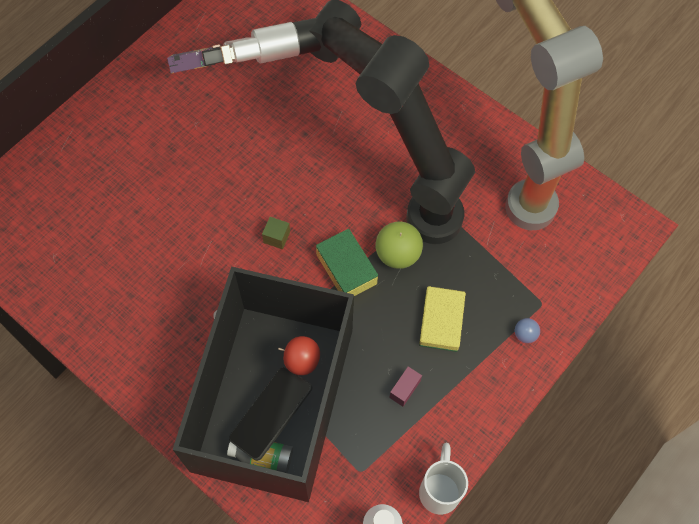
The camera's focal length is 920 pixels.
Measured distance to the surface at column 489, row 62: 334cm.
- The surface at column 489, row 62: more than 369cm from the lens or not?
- No.
